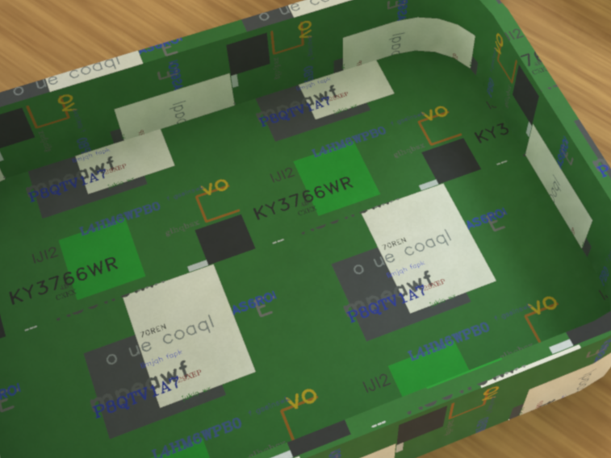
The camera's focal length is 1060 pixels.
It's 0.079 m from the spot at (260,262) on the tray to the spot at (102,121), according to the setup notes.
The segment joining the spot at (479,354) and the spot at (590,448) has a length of 0.047 m.
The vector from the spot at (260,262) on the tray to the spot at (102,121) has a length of 0.079 m.
